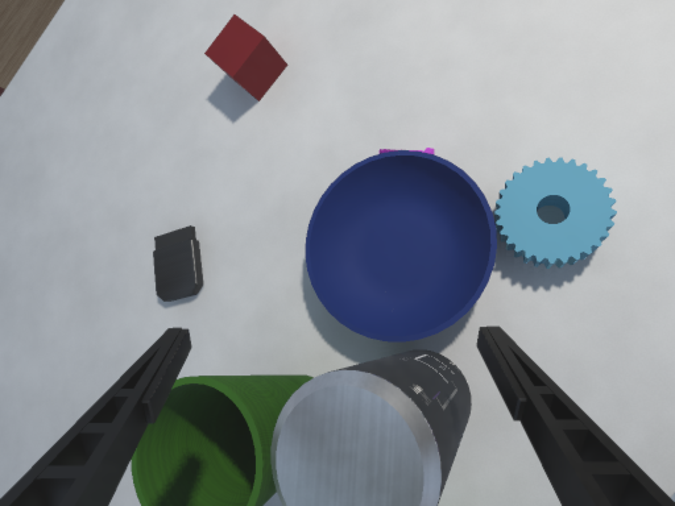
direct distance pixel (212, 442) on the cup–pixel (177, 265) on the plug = 0.135 m
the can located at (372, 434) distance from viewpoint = 0.122 m
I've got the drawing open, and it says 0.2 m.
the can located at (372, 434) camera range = 0.2 m
